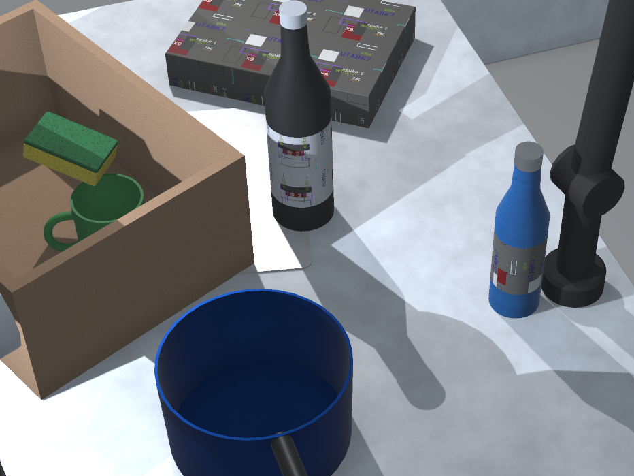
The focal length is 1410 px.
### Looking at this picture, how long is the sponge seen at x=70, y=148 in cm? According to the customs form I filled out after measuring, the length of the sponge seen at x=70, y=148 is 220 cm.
Roughly 10 cm. The 220 cm figure must have the wrong number or unit.

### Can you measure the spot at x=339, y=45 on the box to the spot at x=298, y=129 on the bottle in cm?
Looks like 32 cm.

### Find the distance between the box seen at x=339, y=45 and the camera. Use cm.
189 cm.

